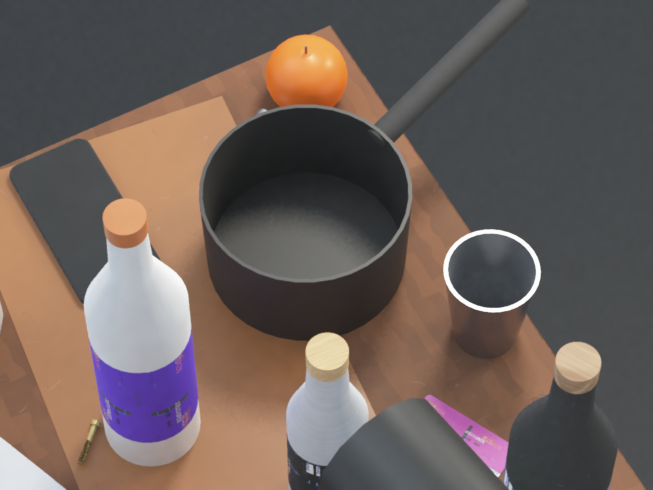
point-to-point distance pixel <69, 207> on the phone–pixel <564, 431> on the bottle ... 2 feet
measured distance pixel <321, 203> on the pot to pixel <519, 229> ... 4 feet
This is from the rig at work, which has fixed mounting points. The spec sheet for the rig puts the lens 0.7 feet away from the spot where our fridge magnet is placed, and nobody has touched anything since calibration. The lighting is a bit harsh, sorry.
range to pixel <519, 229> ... 10 feet
